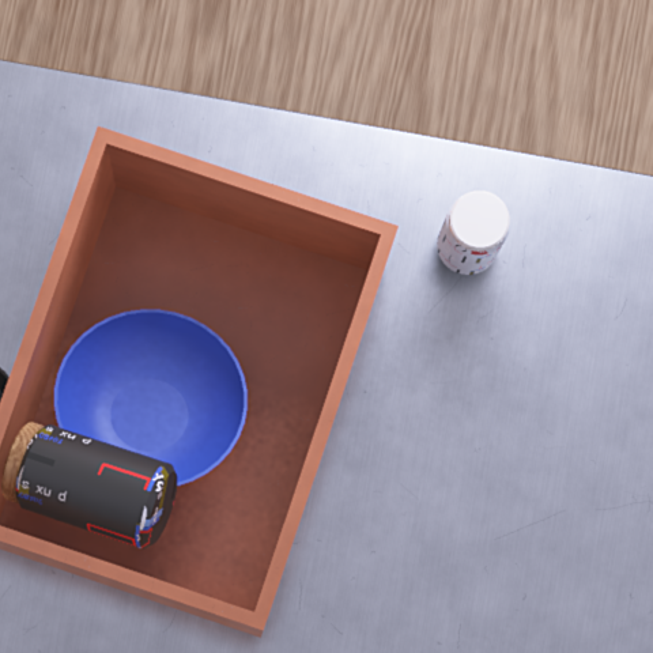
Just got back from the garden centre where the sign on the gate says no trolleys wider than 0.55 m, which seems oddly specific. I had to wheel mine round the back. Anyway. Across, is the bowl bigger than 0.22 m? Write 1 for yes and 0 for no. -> 0
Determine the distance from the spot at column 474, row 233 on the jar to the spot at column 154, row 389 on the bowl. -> Roughly 0.35 m.
